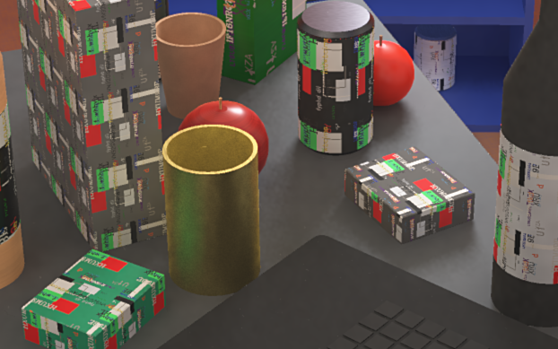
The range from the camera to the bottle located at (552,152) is 122 centimeters.
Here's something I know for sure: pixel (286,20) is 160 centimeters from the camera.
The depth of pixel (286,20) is 160 centimeters.
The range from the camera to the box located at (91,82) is 128 centimeters.
